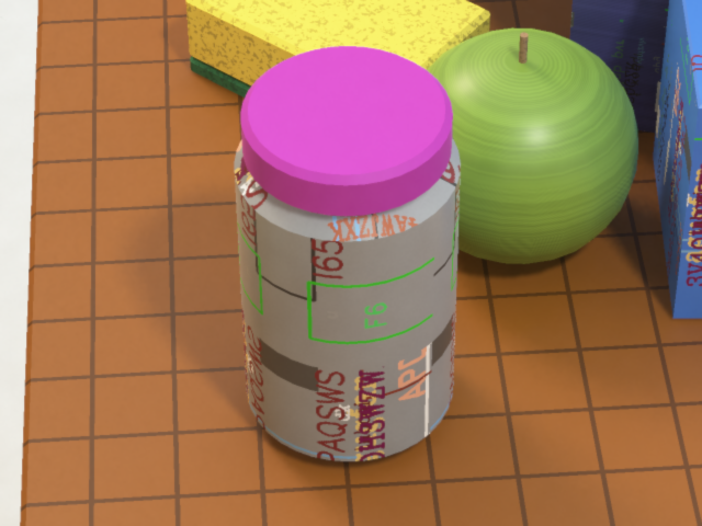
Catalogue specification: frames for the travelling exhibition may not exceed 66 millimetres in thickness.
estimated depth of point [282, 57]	817 millimetres.
